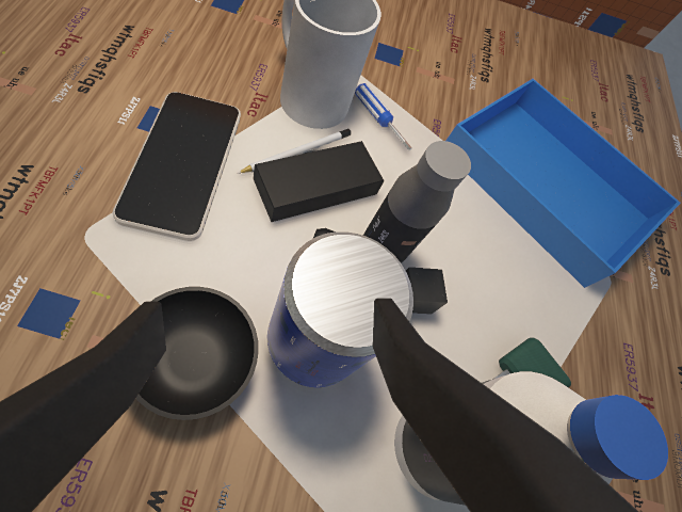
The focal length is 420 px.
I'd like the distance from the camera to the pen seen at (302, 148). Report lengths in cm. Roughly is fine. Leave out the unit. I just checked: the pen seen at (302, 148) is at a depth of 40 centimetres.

40

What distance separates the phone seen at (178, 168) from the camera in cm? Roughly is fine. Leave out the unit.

36

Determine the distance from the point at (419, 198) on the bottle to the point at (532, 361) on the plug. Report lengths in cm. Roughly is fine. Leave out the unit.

17

